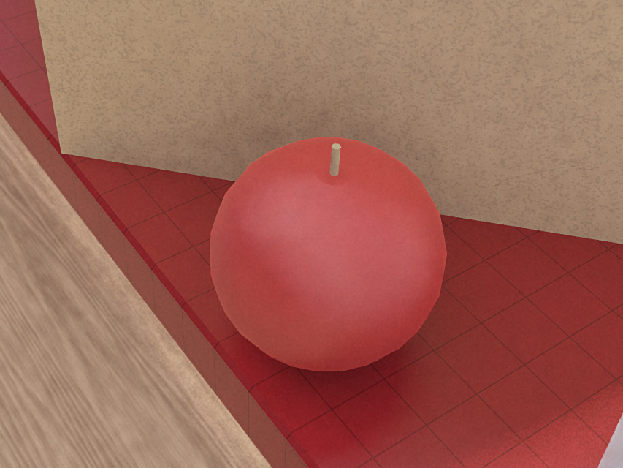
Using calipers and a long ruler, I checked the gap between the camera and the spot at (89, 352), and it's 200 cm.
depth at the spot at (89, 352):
200 cm
